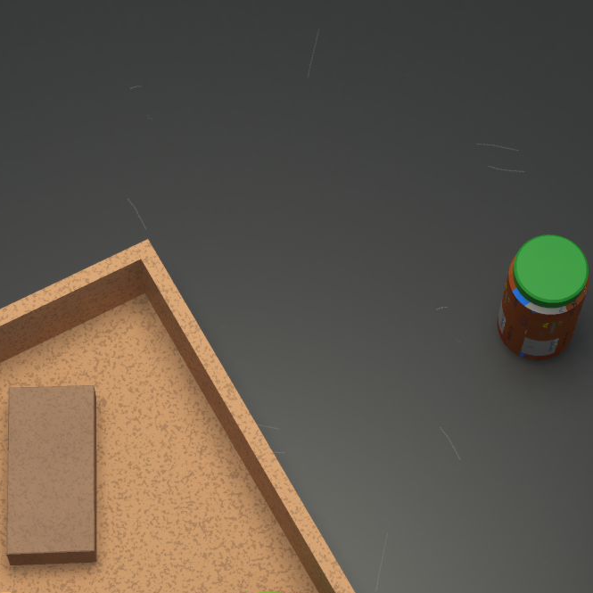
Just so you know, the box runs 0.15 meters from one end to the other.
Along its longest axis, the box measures 0.15 meters.
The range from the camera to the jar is 1.87 meters.
